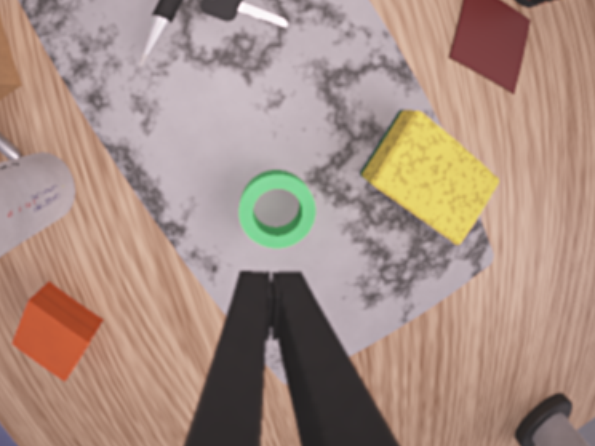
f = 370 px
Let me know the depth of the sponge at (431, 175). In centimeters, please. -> The camera is 22.6 centimeters from the sponge at (431, 175).
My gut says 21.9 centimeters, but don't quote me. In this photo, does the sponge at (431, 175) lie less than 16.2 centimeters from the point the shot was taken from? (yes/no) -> no
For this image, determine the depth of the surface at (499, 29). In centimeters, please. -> It's roughly 23 centimeters from the lens.
